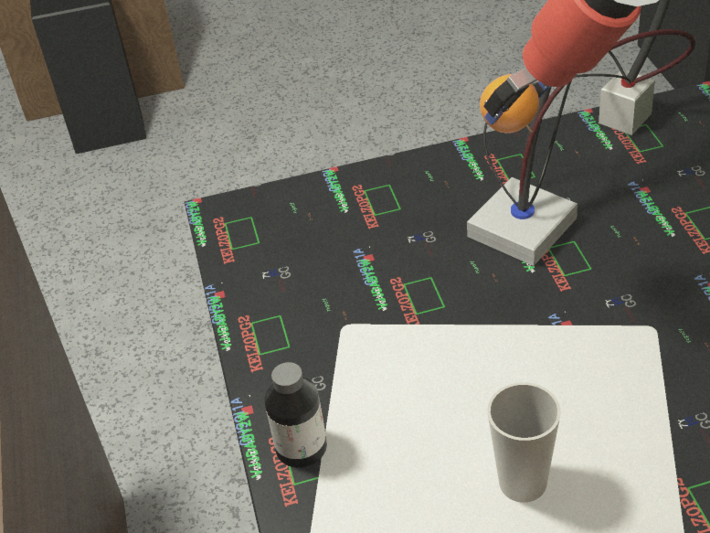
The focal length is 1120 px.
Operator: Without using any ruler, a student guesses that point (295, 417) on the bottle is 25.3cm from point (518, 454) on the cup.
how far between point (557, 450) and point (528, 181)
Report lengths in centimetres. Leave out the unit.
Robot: 36
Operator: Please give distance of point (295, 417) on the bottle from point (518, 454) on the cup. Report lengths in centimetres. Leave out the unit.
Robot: 22.6
